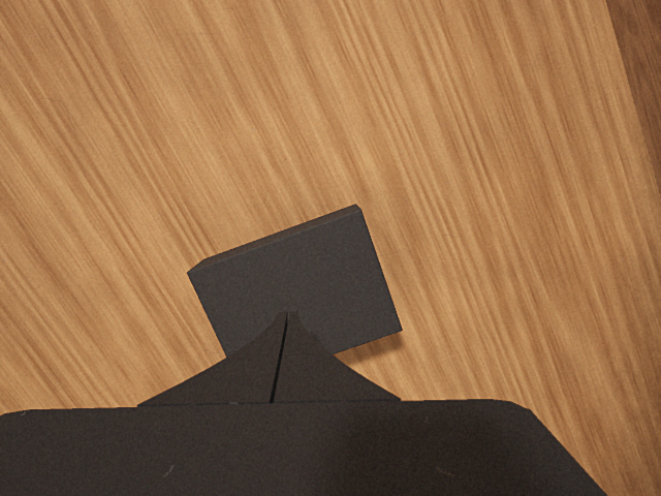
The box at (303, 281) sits 17.4 centimeters from the camera.
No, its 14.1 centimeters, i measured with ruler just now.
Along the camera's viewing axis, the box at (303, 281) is 14.1 centimeters out.
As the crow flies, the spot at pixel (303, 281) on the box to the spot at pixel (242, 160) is 5.8 centimeters.
